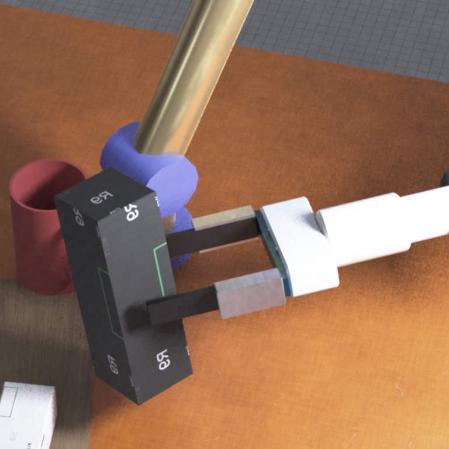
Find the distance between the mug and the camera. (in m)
about 1.81m

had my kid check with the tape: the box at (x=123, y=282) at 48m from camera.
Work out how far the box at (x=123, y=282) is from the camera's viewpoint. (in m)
48m can't be right. It looks like about 1.64m.

